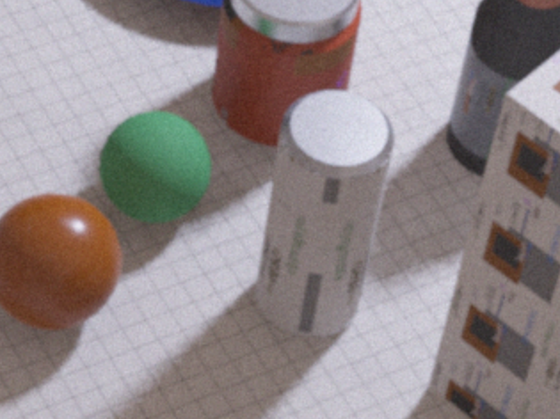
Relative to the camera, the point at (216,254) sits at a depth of 1.26 m.
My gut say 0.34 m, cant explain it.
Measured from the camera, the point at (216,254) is 1.26 m away.
